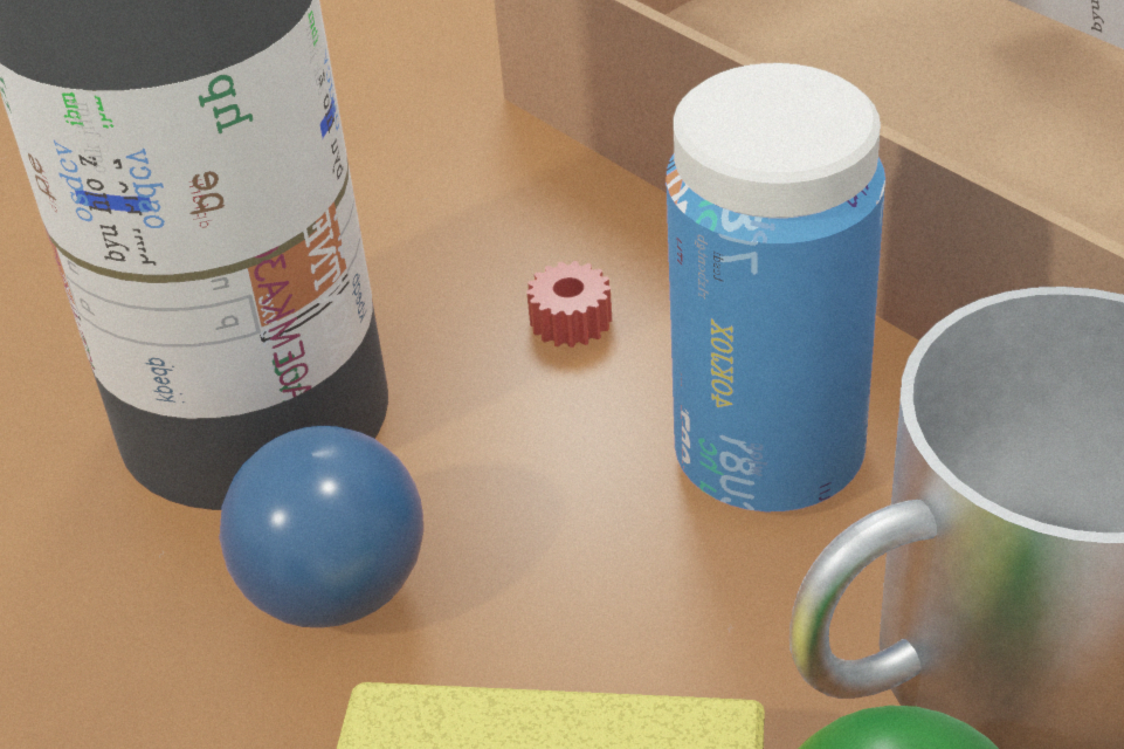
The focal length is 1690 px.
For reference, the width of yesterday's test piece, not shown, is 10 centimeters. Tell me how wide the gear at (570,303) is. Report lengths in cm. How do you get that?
Distance ≈ 57.8 cm
Opposite edges: (529, 308), (610, 300)
Size in the image = √((610 − 529)² + (308 − 300)²) = 81 px
Actual size = distance × size in the image ÷ focal length = 57.8 × 81 ÷ 1690 = 2.8 cm
